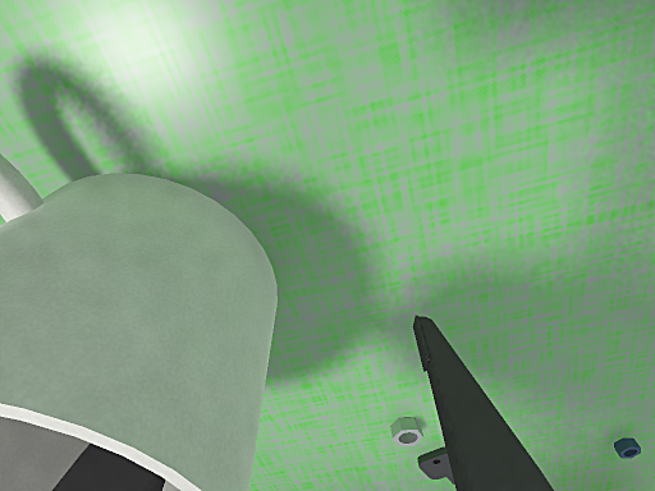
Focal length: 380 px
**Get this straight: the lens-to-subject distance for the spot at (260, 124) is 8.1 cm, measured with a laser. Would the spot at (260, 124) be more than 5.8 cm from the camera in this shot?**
yes

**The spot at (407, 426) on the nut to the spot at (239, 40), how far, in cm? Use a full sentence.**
The Euclidean distance from the spot at (407, 426) on the nut to the spot at (239, 40) measures 12.4 cm.

